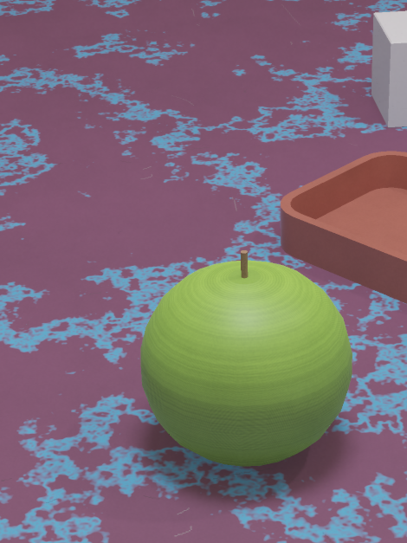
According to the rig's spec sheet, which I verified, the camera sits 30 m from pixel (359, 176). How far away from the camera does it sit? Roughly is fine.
About 30 in, going by the photo. Is 30 m a typo?
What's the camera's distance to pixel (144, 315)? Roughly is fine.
Roughly 26 in
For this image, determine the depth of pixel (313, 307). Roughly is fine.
Roughly 21 in
